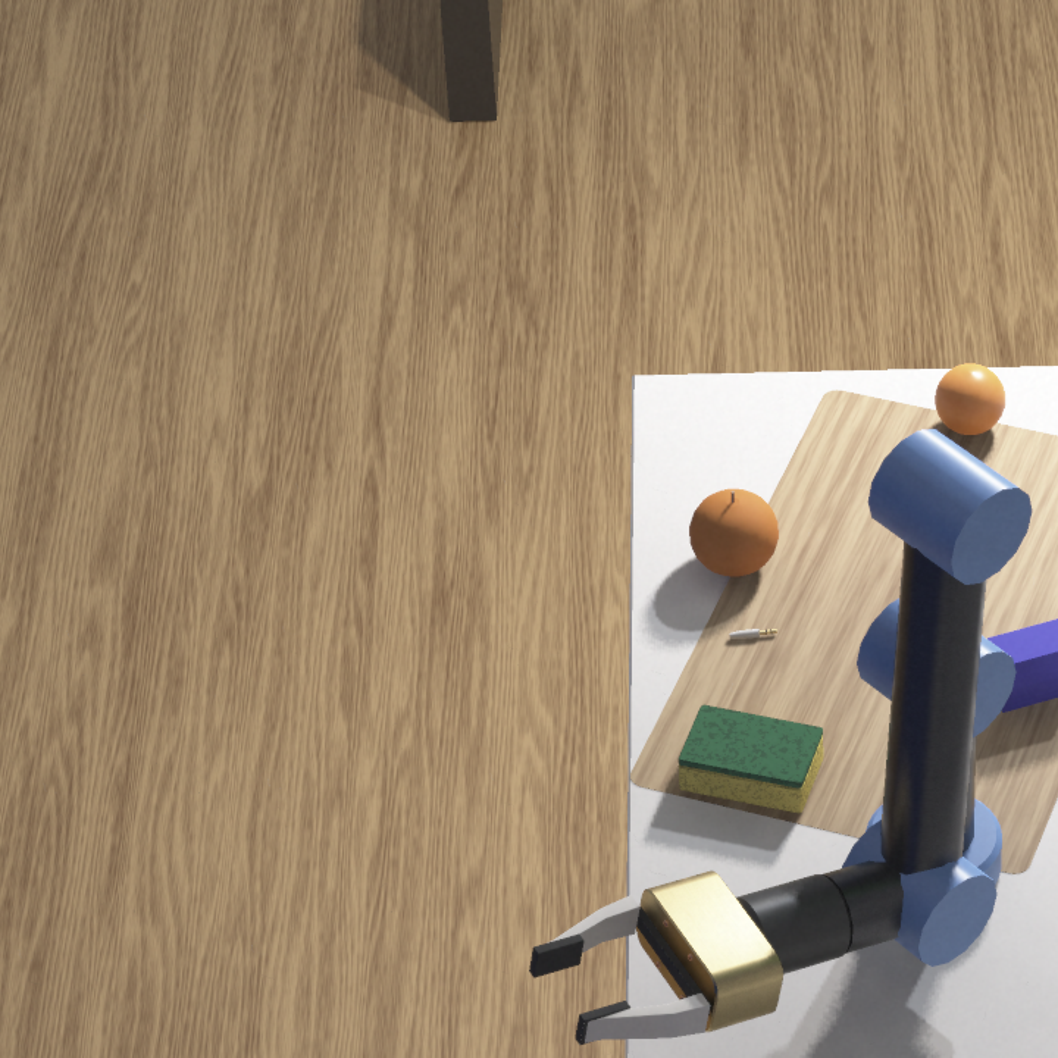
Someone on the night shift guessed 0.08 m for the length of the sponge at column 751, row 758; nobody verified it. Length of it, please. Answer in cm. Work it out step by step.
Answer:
Depth ≈ 312.8 cm
Edges: (684, 746), (817, 771)
Size in pixels = √((817 − 684)² + (771 − 746)²) = 135 px
Focal length ≈ 4310 px
Actual size = depth × size in pixels ÷ focal length = 312.8 × 135 ÷ 4310 = 9.8 cm
